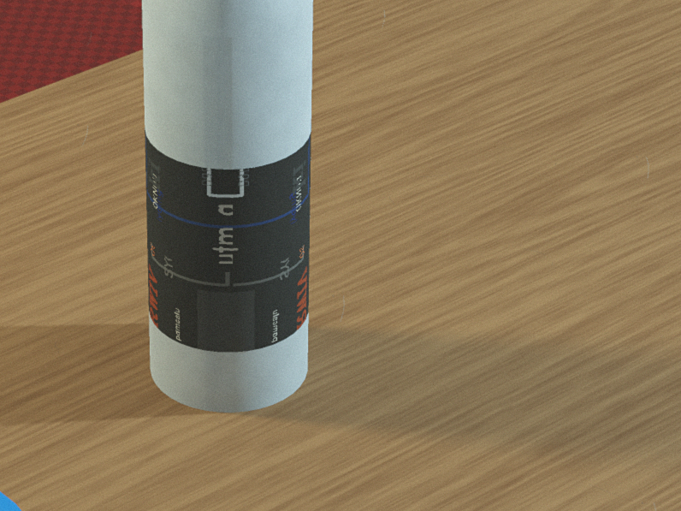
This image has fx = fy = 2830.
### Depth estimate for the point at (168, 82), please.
4.7 ft.

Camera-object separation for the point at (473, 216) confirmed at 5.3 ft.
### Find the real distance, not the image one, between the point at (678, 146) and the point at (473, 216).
0.5 ft

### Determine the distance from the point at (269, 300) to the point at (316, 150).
It comes to 0.9 ft.

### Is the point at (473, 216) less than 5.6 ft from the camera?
Yes.

